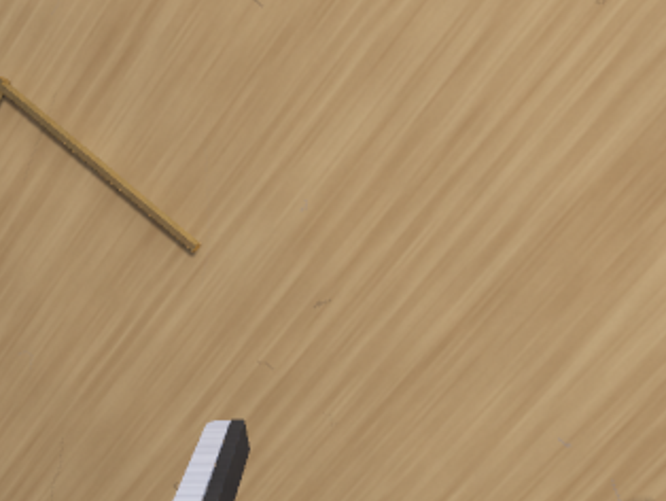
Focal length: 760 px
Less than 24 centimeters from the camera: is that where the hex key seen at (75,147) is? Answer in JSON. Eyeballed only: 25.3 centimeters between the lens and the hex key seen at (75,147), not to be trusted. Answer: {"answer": true}
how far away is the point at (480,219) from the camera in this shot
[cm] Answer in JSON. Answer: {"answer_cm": 16.5}
